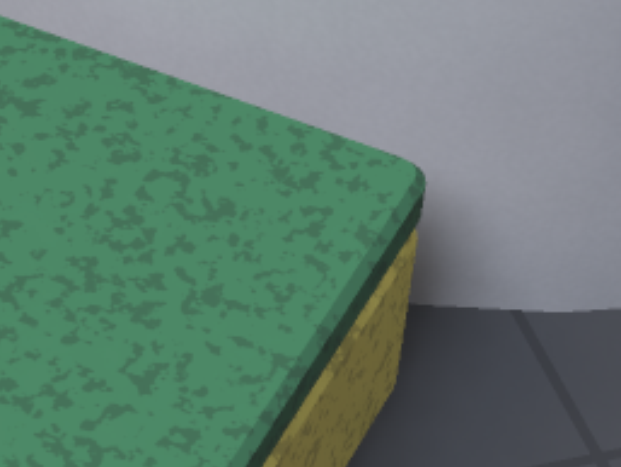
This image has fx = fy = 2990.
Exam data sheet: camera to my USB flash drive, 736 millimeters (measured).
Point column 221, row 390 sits 252 millimeters from the camera.
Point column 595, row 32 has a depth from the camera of 279 millimeters.
